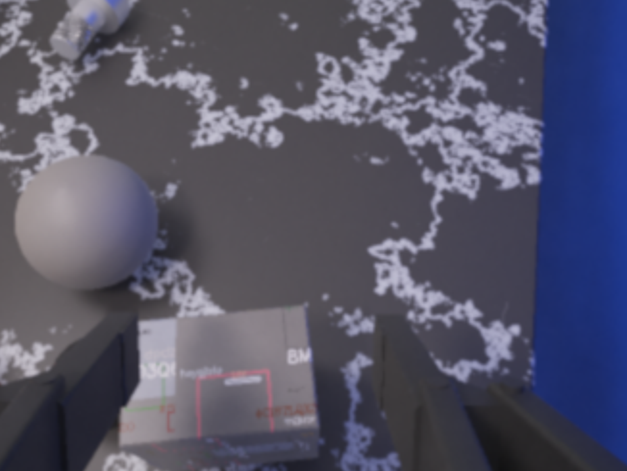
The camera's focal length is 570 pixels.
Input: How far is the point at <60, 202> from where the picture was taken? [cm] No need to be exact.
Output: approximately 25 cm
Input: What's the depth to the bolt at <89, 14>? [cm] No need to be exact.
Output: approximately 36 cm
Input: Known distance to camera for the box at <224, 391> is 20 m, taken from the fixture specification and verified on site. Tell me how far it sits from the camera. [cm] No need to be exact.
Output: That 20 m doesn't fit this picture. I'd estimate 20 cm.
